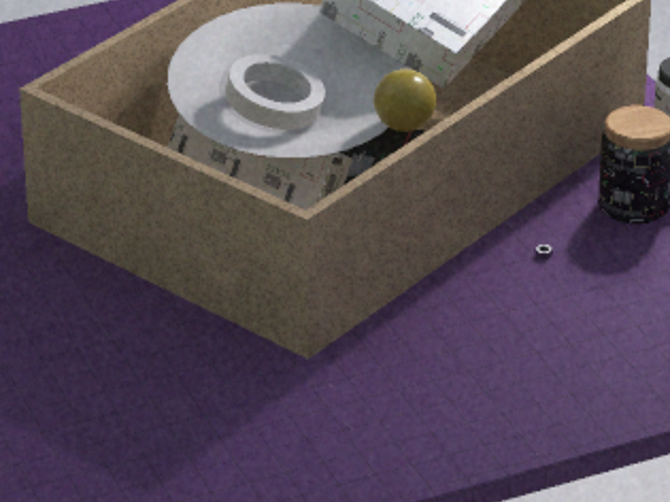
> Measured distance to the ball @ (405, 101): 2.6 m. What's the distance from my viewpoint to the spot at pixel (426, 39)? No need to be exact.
2.7 m.
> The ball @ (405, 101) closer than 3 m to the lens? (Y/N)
Y
